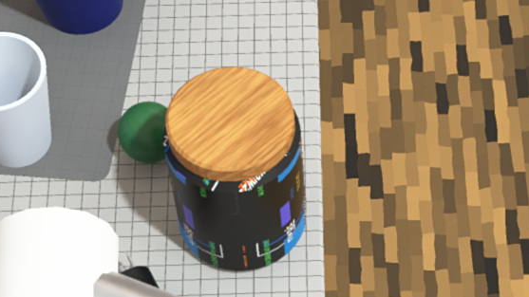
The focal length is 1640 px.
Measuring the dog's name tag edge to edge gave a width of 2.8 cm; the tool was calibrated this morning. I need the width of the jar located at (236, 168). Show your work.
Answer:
Depth ~ 103.1 cm
Opposite edges: (169, 173), (302, 164)
Size in the image = sqrt((302 - 169)**2 + (173 - 164)**2) = 133 px
True size = depth * size in the image / focal length = 103.1 * 133 / 1640 = 8.4 cm
